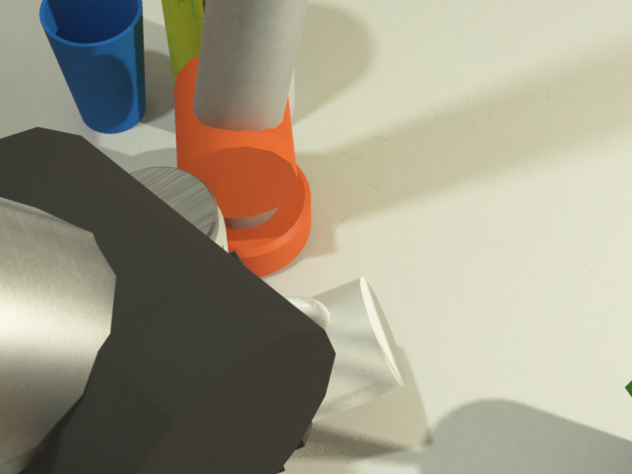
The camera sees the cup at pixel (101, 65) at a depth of 32 in.
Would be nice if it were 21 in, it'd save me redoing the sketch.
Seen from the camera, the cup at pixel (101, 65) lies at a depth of 32 in.
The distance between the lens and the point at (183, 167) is 28 in.
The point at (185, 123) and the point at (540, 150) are 11 in apart.
